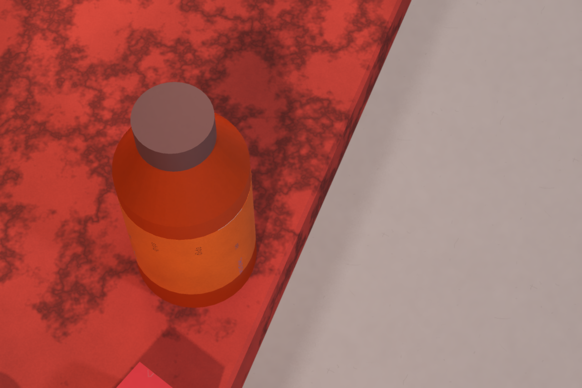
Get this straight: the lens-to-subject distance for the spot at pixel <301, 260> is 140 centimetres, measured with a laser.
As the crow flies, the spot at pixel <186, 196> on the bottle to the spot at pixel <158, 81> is 14.1 centimetres.
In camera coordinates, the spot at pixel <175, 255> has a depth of 45.6 centimetres.
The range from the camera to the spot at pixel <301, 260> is 140 centimetres.
